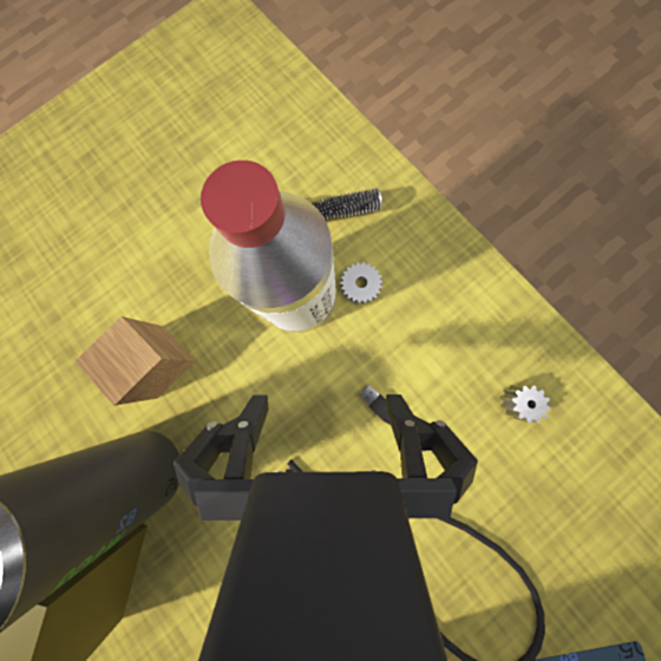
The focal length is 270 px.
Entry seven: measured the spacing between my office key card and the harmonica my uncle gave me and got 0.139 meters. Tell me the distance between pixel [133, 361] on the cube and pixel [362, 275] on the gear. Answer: 0.19 meters
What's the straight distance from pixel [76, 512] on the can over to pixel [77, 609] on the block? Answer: My estimate is 0.092 meters.
